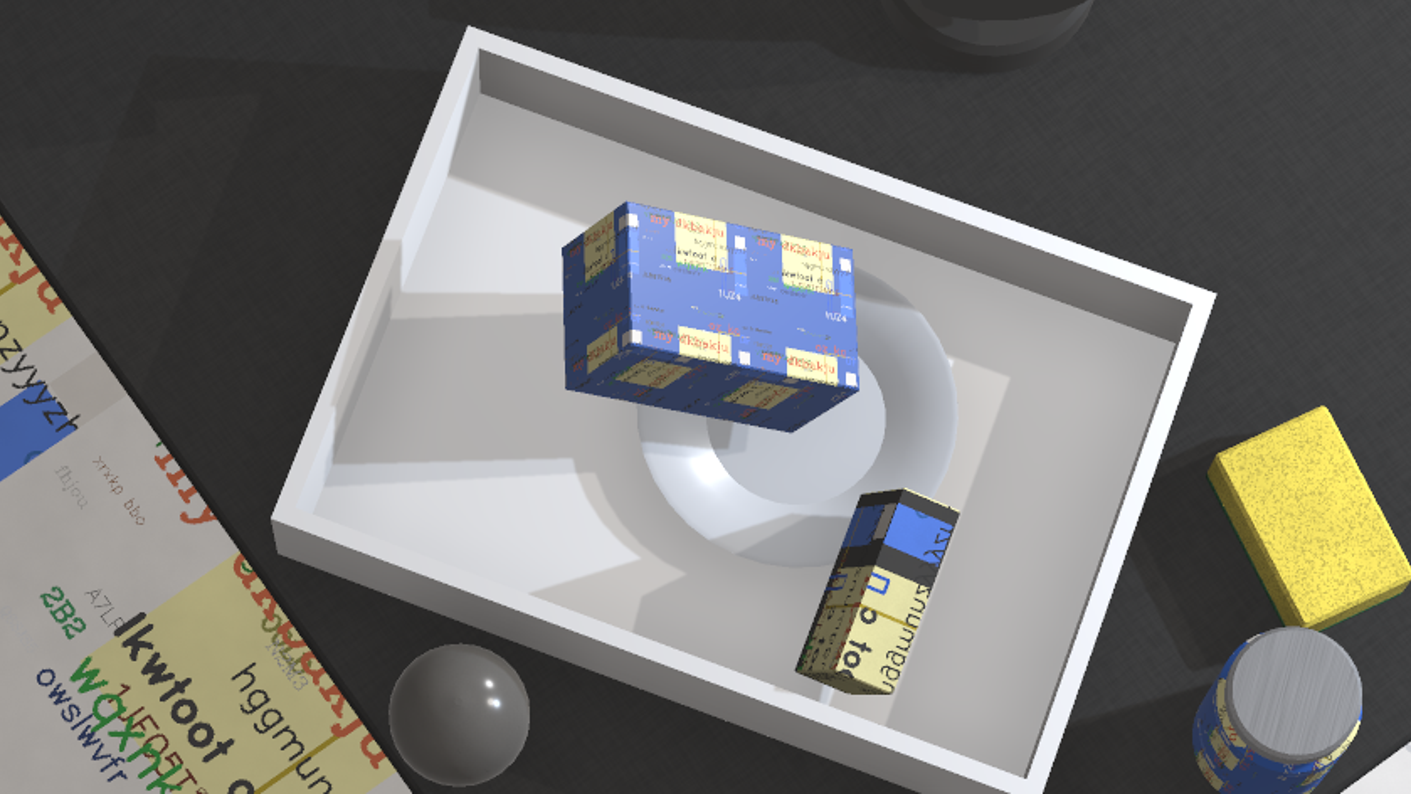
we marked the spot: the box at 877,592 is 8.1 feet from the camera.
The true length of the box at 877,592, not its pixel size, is 0.3 feet.
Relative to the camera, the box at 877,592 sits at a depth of 8.1 feet.
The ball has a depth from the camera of 8.1 feet.
